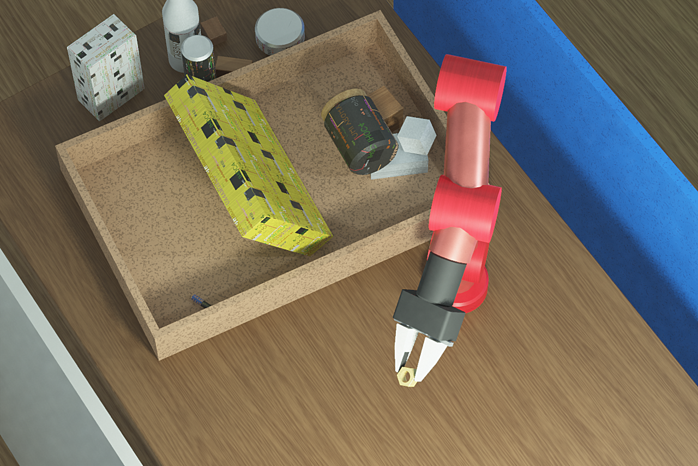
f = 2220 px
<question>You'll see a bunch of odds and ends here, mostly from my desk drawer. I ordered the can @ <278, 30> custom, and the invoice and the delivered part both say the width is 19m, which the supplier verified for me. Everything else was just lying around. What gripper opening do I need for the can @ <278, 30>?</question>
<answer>Roughly 0.09m. The 19m figure must have the wrong number or unit.</answer>
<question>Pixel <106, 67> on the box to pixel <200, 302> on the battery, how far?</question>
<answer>0.42m</answer>
